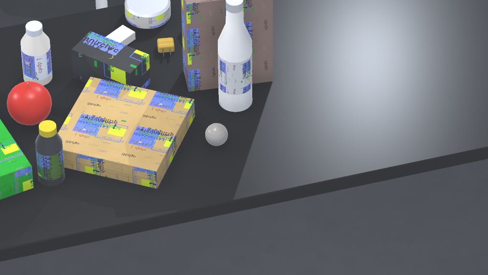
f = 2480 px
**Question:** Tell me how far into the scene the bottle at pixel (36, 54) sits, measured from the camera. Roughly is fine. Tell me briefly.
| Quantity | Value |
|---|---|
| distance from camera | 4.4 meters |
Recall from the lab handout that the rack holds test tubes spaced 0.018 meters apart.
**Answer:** No need to estimate: it's 4.4 meters.

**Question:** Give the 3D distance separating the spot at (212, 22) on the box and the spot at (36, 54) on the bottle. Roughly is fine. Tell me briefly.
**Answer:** It comes to 0.3 meters.

